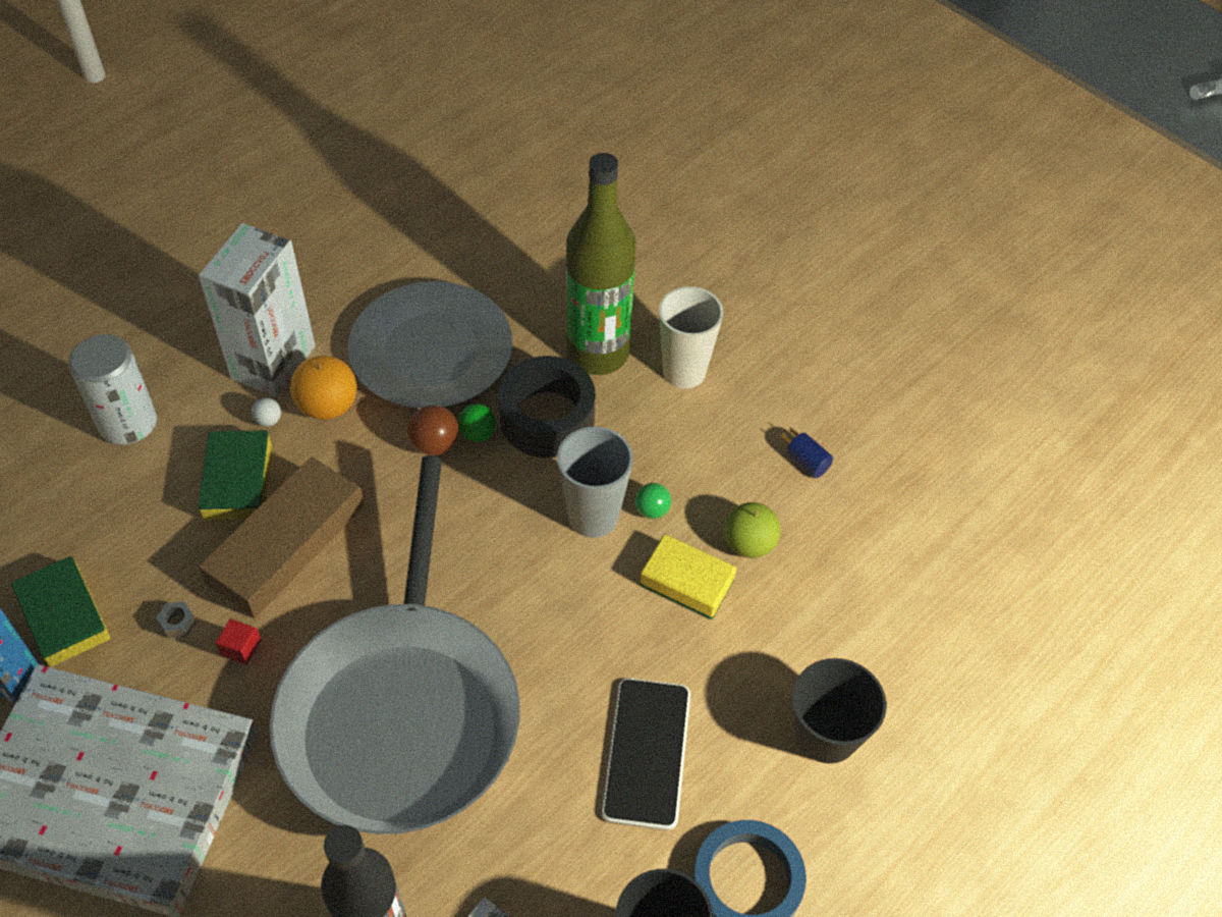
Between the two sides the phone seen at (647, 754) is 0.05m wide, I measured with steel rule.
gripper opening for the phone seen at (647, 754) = 0.05m
